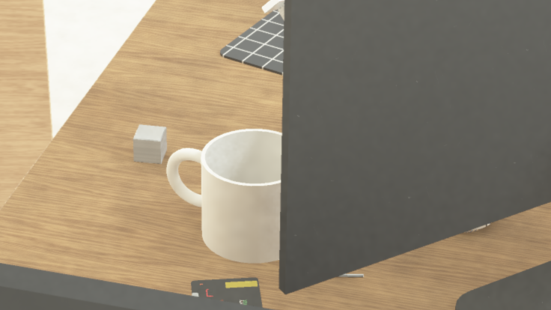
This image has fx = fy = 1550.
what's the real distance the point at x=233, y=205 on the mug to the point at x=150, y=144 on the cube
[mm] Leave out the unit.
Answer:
169
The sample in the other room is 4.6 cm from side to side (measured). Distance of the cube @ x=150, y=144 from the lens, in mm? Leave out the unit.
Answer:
1382
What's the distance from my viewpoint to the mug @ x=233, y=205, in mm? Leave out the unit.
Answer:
1240
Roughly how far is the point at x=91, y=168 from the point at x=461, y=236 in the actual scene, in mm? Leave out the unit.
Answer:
335
